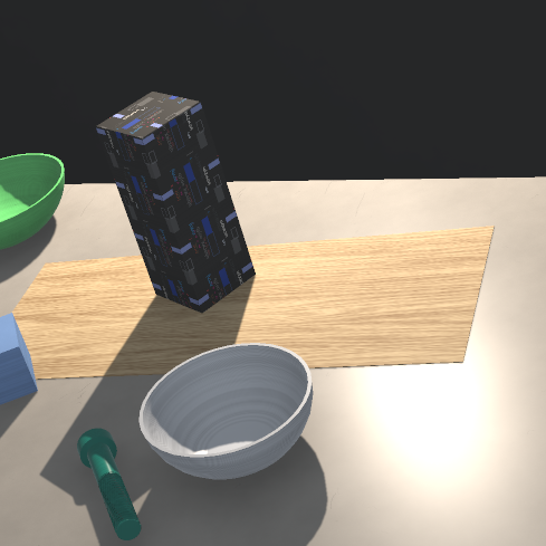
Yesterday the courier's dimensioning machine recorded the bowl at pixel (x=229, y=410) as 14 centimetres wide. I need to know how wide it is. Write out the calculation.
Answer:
True size = 14.0 cm (given)
Answer: 14.0 cm
